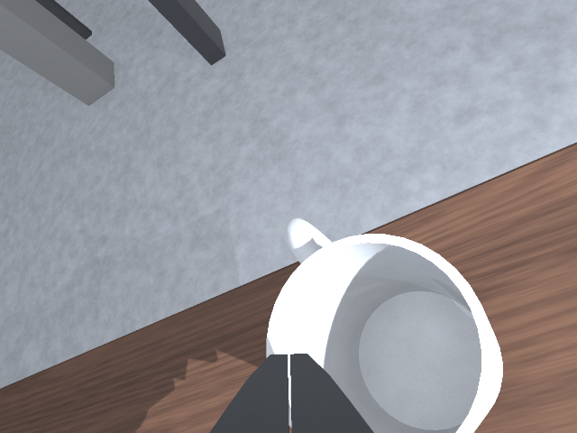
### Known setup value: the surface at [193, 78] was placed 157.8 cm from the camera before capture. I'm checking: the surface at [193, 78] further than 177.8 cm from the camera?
no

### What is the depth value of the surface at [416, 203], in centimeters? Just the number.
98

